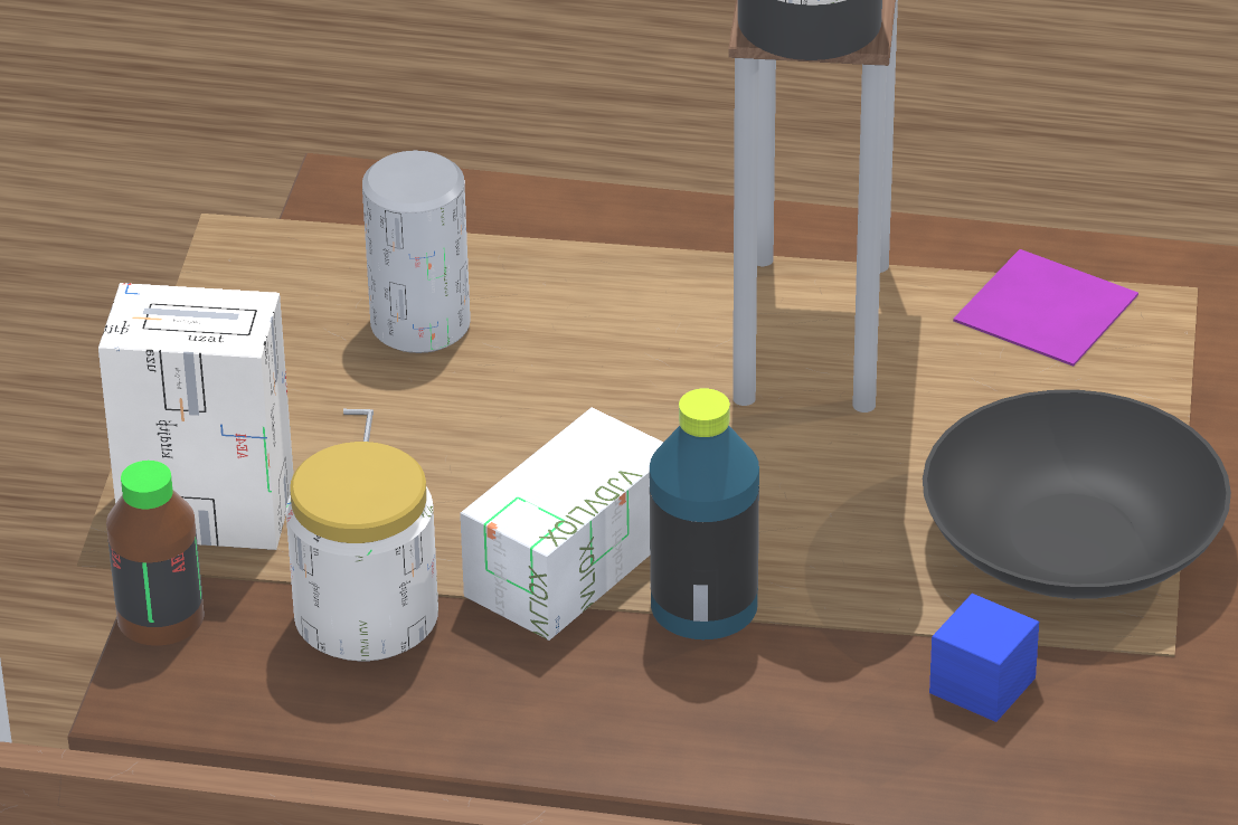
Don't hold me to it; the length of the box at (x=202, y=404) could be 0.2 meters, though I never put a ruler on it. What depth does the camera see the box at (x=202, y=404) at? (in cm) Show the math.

Actual size ≈ 16.6 cm
Edges: (186, 288), (206, 544)
Size in the image = √((206 - 186)² + (544 - 288)²) = 257 px
Focal length ≈ 4430 px
Depth = focal length · actual size / size in the image = 4430 · 16.6 / 257 = 286.1 cm
